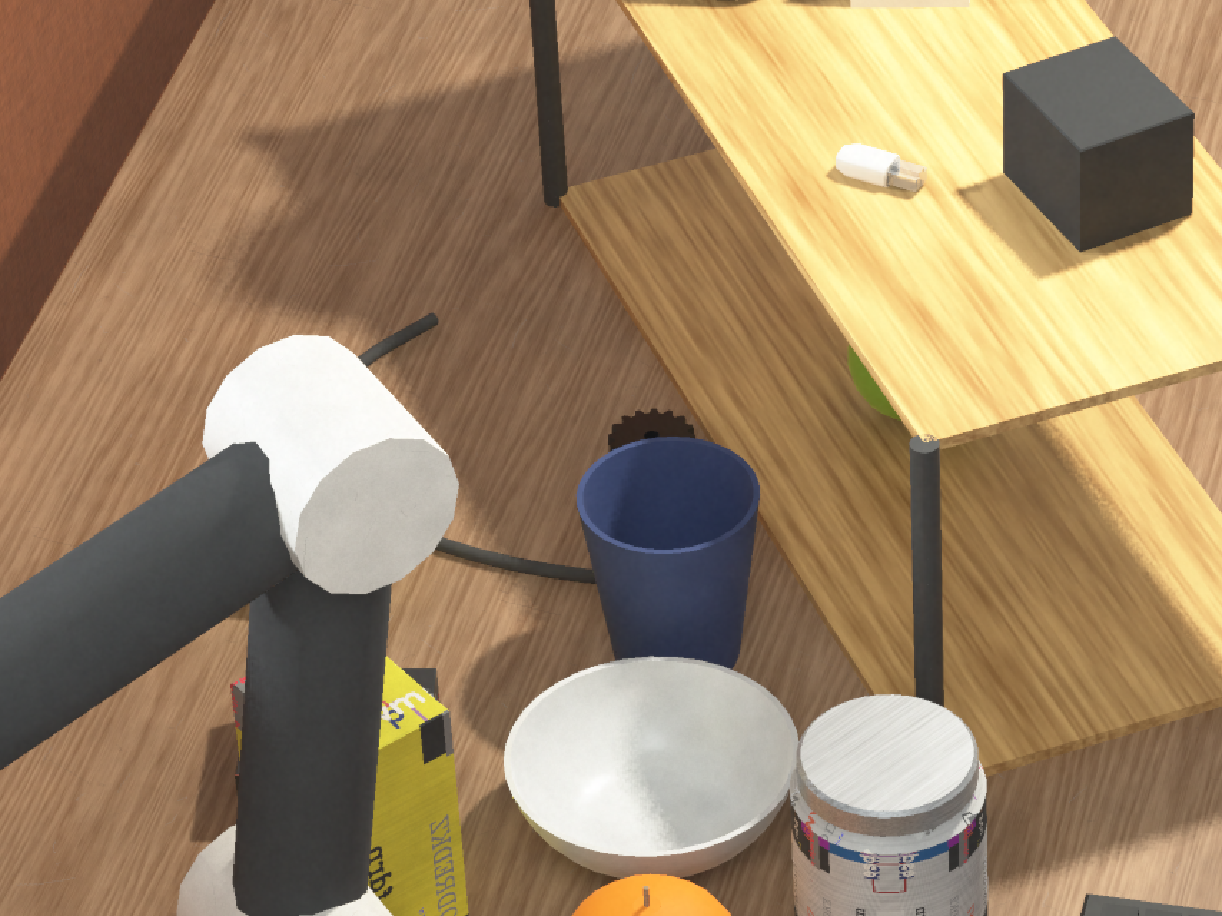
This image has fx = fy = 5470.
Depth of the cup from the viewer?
Estimated at 2.58 meters.
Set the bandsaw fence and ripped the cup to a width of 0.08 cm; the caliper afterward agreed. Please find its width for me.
It looks closer to 0.08 meters, so I'd double-check that 0.08 cm.
